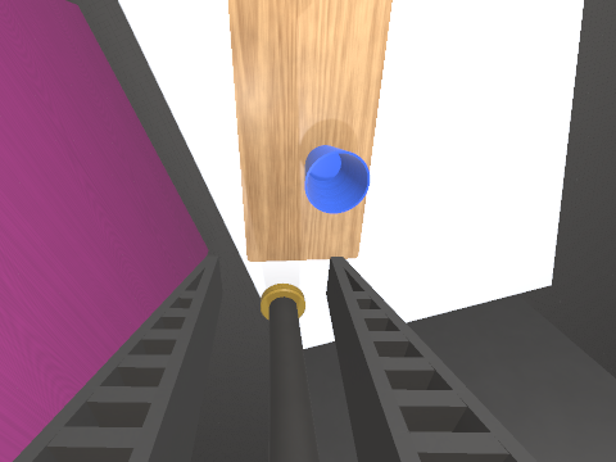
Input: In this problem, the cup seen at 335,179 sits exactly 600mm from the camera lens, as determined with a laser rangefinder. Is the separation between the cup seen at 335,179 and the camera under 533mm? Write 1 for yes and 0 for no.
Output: 0
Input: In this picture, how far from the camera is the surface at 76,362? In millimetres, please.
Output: 581mm
